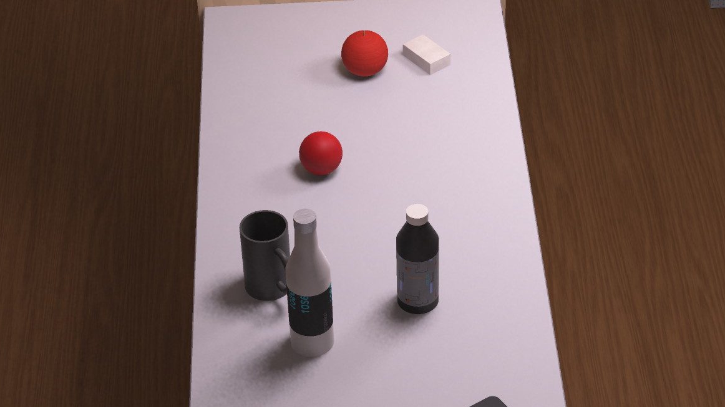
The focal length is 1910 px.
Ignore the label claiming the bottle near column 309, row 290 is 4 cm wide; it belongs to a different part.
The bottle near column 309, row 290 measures 6 cm across.
